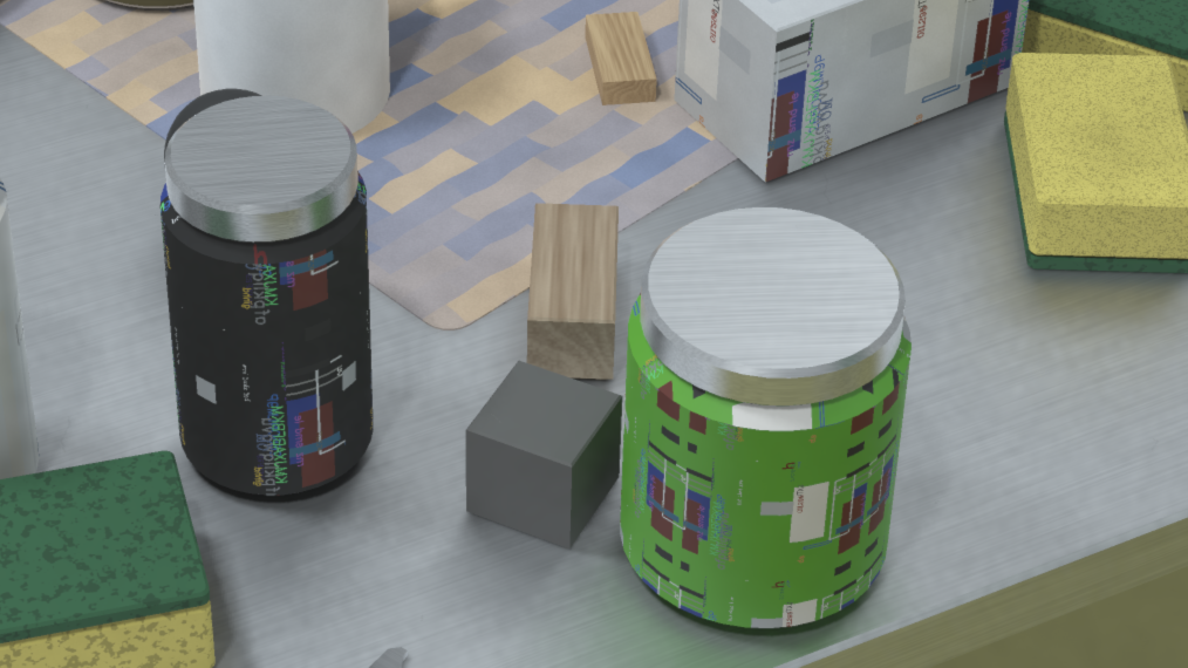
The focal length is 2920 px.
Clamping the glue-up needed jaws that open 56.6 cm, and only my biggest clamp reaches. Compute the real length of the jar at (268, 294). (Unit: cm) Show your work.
Depth ~ 96.3 cm
Endpoints: (259, 96), (274, 495)
Span in the image = sqrt((274 - 259)**2 + (495 - 96)**2) = 399 px
Physical span = depth * span in the image / focal length = 96.3 * 399 / 2920 = 13.2 cm
